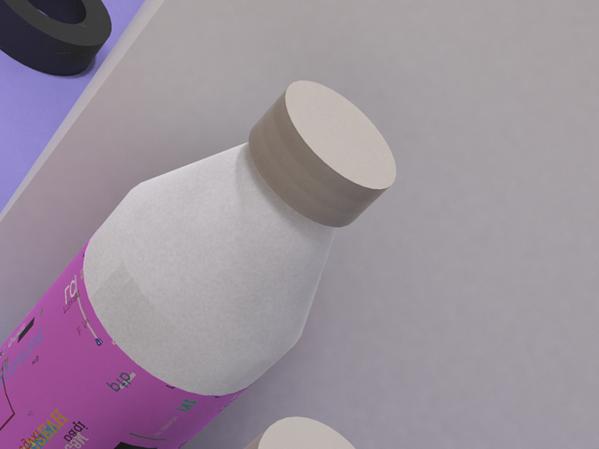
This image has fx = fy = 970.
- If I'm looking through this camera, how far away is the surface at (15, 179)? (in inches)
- about 14.4 inches
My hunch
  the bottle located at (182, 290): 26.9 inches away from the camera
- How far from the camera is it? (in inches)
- about 8.1 inches
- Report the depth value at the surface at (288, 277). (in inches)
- about 8.2 inches
